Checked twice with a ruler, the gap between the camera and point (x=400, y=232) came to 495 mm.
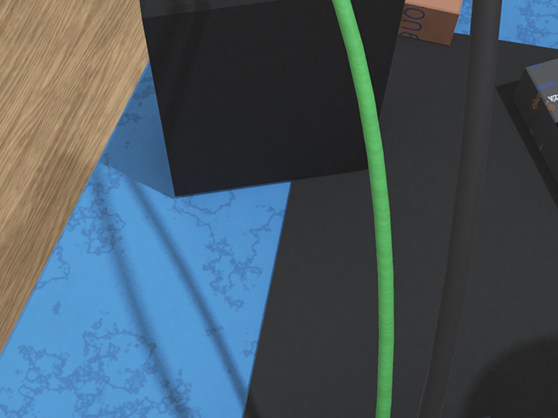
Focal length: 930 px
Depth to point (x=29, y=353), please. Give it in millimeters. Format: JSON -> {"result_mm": 465}
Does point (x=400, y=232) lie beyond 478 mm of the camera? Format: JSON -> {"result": true}
